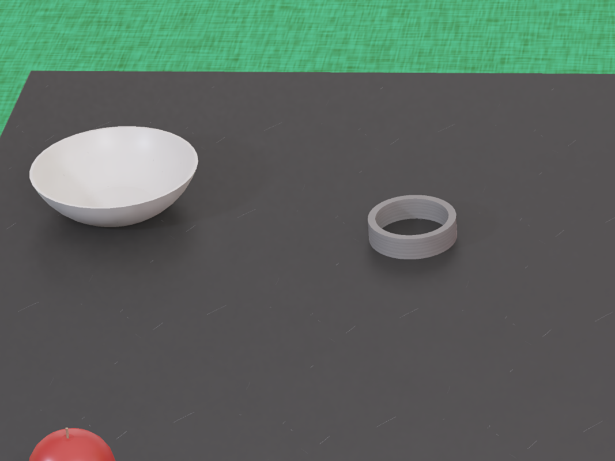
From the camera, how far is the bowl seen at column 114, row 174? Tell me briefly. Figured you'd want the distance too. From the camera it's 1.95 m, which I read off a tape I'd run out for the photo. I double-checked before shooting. The stated value is 1.95 m.
